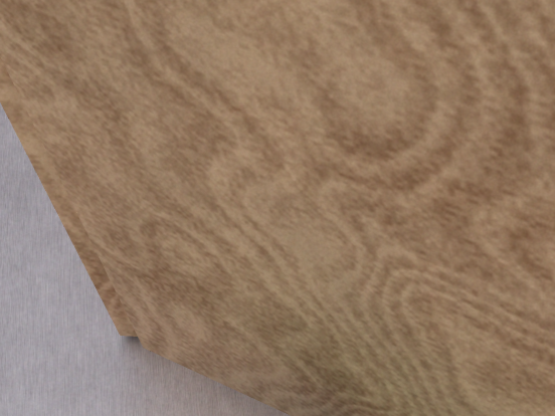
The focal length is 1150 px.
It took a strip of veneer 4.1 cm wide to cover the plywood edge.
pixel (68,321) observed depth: 61.2 cm
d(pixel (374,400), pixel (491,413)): 6.4 cm
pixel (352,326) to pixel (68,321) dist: 21.8 cm
